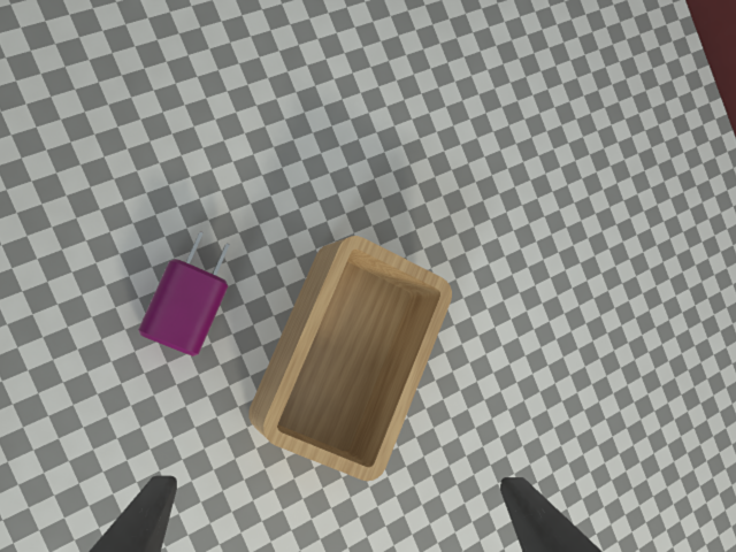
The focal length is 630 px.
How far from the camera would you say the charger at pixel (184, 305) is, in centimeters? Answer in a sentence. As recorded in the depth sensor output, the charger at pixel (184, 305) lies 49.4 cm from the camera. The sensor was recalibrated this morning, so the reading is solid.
The distance between the lens and the charger at pixel (184, 305) is 49.4 cm.

